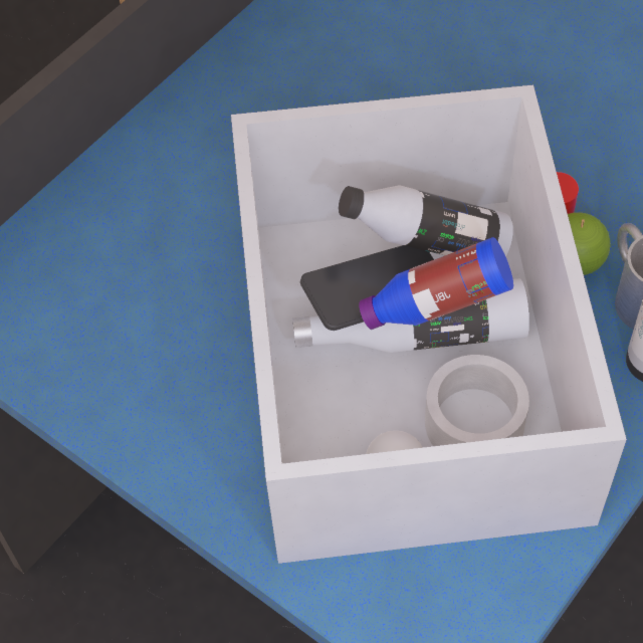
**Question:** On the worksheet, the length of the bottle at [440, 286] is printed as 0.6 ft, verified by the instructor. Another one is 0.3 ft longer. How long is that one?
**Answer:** 0.9 ft

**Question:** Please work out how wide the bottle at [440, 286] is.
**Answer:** 0.2 ft

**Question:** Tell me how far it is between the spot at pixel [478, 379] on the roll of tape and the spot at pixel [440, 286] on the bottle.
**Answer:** 0.6 ft

